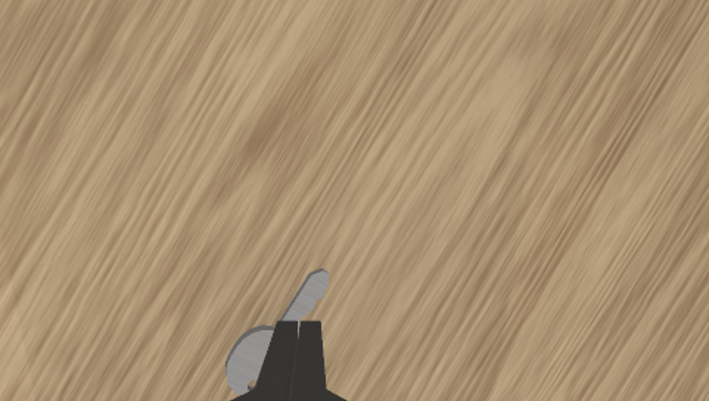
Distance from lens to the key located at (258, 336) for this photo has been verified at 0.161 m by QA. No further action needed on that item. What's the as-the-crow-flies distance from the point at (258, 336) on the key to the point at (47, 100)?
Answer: Roughly 0.084 m.
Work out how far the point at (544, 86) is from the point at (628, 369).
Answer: Roughly 0.109 m.
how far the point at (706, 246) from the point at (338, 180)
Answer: Roughly 0.141 m.
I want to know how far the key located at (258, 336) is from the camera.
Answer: 0.161 m.
